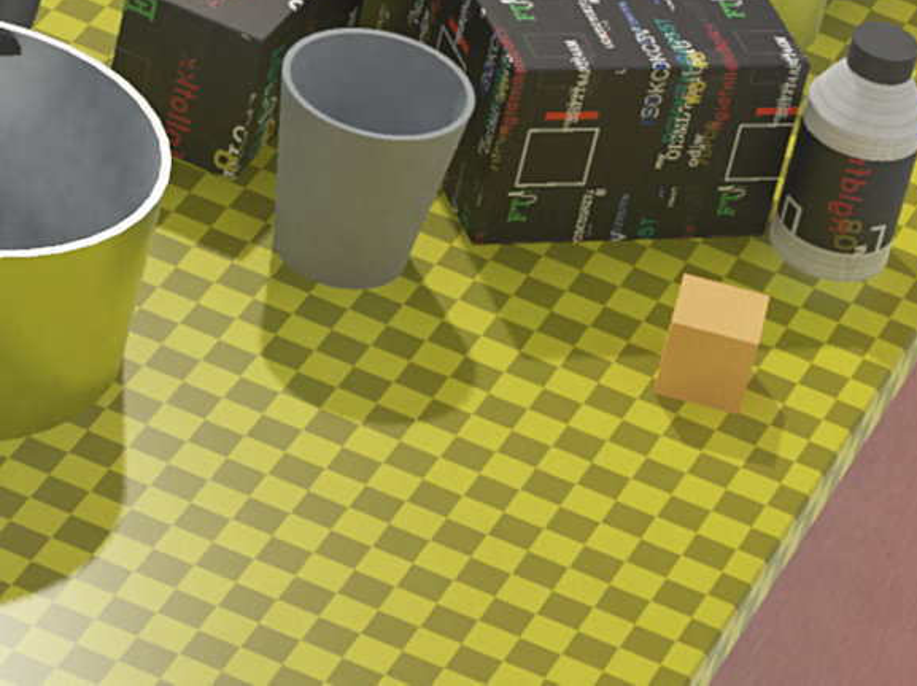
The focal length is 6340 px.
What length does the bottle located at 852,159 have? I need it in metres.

Approximately 0.12 meters

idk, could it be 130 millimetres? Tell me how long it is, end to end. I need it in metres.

Approximately 0.12 meters

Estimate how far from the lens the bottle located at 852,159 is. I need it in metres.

Approximately 2.75 meters

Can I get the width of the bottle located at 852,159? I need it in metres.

Approximately 0.05 meters

